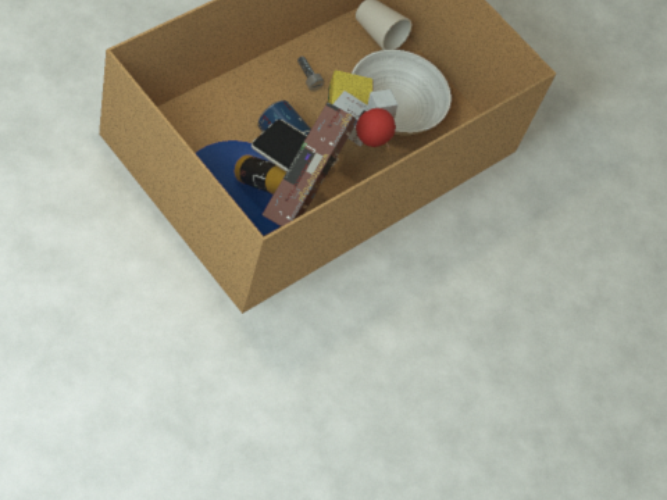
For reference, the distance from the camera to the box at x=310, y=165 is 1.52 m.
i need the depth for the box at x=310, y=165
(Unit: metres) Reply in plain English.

Depth: 1.52 m.

